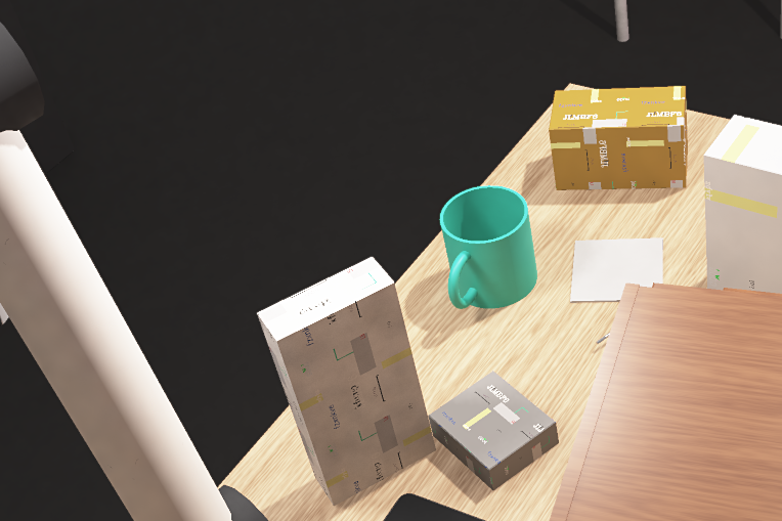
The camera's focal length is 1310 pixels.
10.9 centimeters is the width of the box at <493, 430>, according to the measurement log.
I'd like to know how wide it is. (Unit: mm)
109 millimeters
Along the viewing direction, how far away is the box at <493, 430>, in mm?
1531 millimeters
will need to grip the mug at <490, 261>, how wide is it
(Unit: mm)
112 millimeters
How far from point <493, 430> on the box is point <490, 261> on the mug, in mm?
250 millimeters
